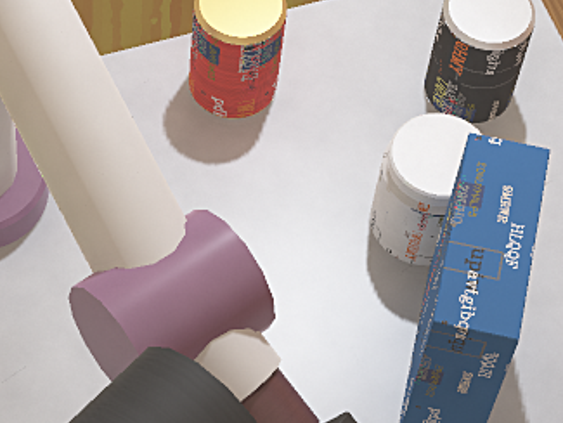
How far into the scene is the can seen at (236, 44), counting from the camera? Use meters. I'd estimate 1.559 meters.
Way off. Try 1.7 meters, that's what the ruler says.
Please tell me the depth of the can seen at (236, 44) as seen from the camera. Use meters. Using the given value, 1.7 meters.
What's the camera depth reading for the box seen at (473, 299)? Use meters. The depth is 1.462 meters.
